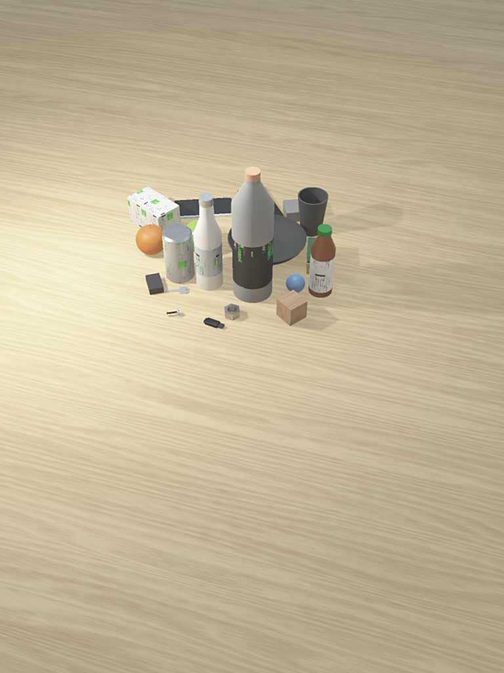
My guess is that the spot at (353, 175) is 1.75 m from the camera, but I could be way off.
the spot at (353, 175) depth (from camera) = 2.15 m.
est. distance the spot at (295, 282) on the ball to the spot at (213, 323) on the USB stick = 0.2 m.
